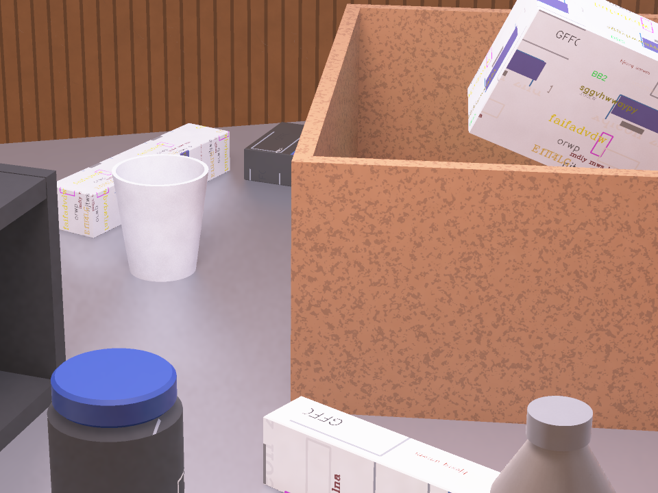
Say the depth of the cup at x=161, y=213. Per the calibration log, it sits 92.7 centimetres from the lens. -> 92.7 centimetres
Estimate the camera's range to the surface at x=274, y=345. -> approximately 87.3 centimetres
